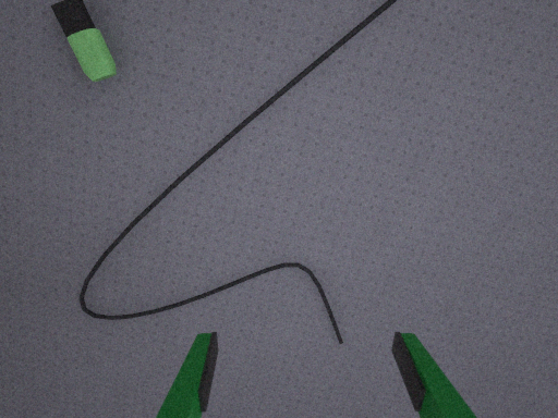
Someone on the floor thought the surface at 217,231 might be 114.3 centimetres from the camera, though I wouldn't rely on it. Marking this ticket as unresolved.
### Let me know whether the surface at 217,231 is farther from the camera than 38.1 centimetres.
no

